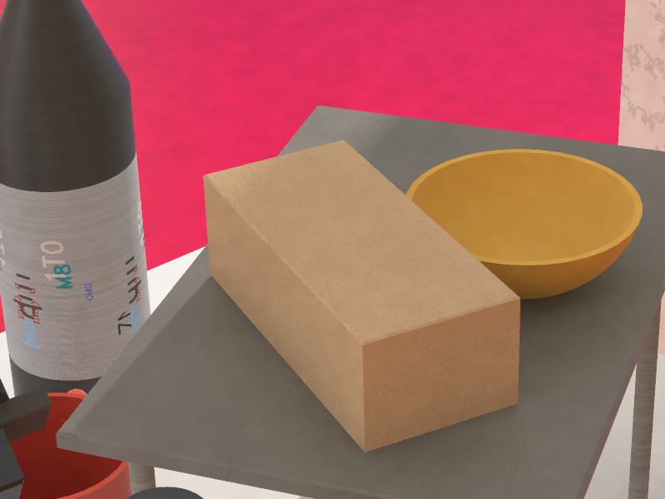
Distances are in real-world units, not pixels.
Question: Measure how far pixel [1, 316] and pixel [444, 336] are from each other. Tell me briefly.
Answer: 2260 millimeters or so.

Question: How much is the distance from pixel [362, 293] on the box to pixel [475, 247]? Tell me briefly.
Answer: Looks like 124 millimeters.

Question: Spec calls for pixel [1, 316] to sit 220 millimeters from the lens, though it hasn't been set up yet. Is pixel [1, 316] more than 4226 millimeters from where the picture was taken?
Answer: No

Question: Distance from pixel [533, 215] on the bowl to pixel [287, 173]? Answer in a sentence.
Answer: That's roughly 114 millimeters.

